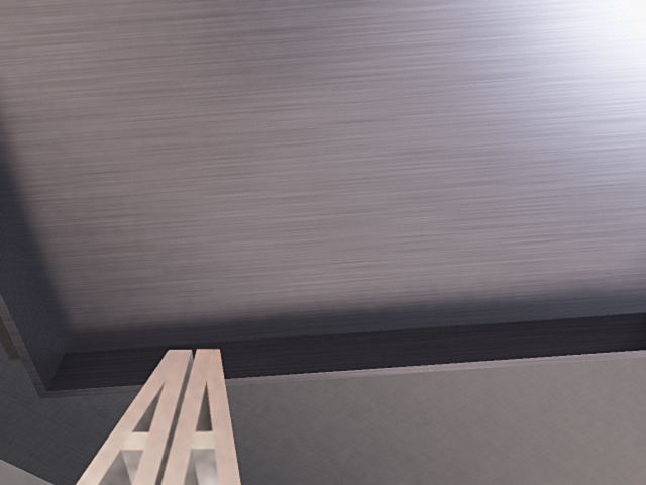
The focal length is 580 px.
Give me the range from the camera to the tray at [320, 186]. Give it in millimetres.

246 mm

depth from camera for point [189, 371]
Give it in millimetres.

118 mm

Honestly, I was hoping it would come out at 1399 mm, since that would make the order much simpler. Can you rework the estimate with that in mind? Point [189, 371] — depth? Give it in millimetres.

118 mm

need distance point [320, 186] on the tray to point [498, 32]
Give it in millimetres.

91 mm

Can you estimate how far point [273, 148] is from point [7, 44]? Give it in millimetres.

103 mm

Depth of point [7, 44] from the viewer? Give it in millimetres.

211 mm

